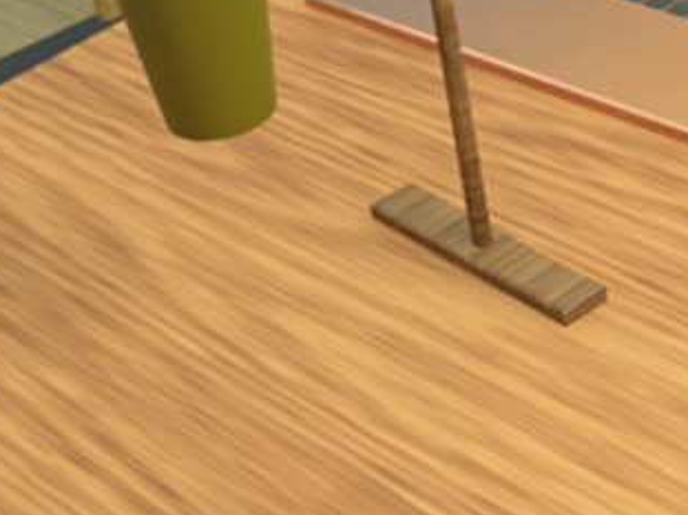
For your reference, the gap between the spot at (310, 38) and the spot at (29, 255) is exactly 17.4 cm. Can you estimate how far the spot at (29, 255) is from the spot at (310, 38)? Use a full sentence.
Going straight from the spot at (310, 38) to the spot at (29, 255) covers 17.4 cm.

